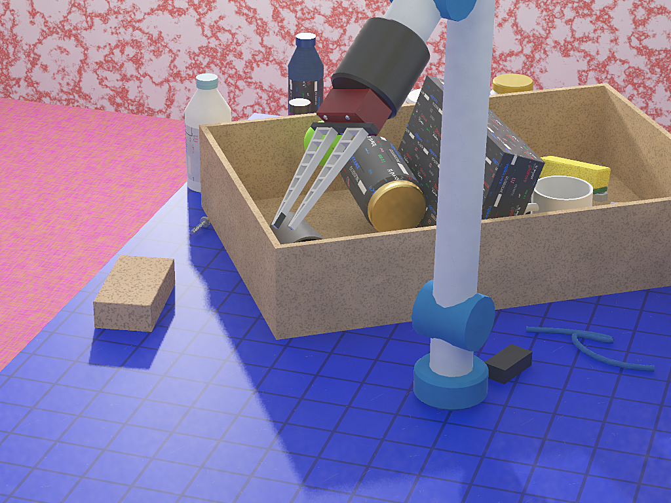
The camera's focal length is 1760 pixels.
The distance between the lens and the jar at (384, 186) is 2.22 m.
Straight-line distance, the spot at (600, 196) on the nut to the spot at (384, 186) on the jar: 0.37 m.
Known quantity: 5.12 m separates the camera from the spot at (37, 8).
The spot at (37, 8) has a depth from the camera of 5.12 m.
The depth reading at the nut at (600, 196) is 2.43 m.
